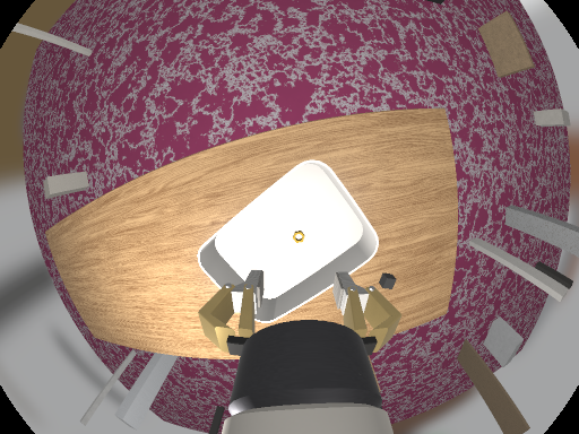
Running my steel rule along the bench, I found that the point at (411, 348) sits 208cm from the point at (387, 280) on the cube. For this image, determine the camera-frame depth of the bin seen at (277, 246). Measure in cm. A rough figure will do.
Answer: about 39cm
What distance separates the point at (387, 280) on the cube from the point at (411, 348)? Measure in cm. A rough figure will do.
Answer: 208cm
